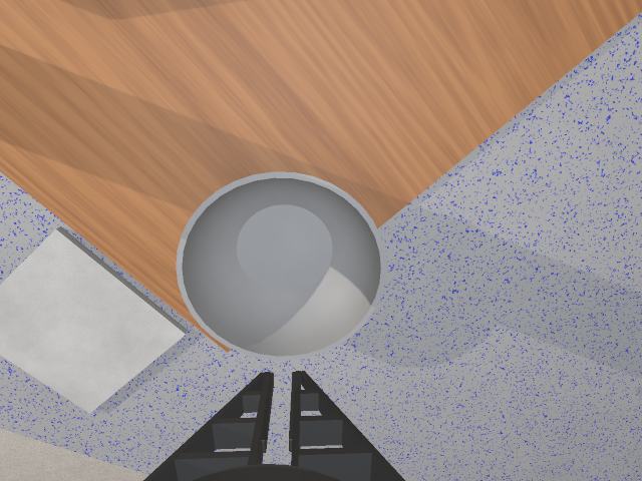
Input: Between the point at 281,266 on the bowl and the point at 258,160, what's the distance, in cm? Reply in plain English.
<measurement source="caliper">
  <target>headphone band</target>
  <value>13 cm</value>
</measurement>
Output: Straight-line distance, the point at 281,266 on the bowl to the point at 258,160: 6.5 cm.
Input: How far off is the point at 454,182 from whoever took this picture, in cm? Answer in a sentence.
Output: Measured from the camera, the point at 454,182 is 22.8 cm away.
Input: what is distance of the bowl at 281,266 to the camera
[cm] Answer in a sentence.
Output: The bowl at 281,266 sits 23.3 cm from the camera.
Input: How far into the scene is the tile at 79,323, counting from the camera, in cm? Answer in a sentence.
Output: Along the camera's viewing axis, the tile at 79,323 is 24.2 cm out.
